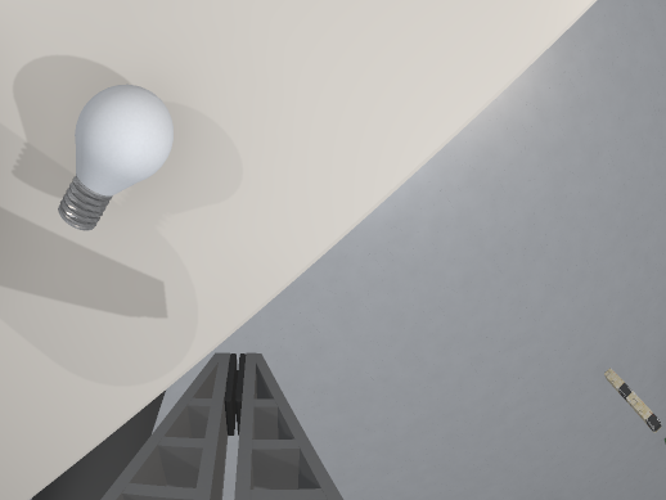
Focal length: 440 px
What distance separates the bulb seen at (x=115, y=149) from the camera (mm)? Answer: 100 millimetres
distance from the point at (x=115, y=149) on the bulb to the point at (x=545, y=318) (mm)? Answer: 1360 millimetres
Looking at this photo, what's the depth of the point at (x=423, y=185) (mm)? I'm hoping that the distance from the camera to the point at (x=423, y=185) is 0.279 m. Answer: 1038 millimetres
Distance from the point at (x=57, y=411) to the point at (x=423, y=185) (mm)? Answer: 968 millimetres
